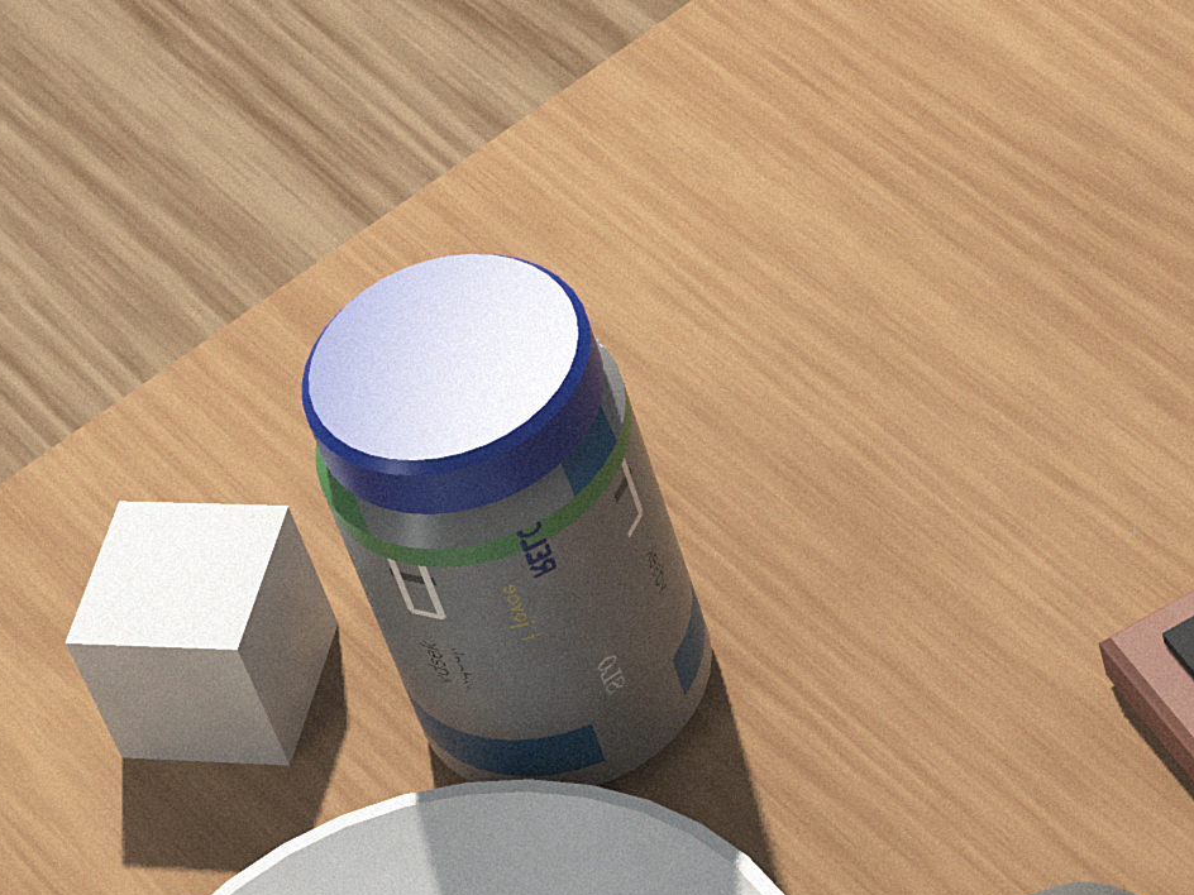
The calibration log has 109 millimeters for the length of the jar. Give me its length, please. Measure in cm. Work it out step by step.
True size ~ 10.9 cm (from the question)
No estimate is needed, so the answer is 10.9 cm.
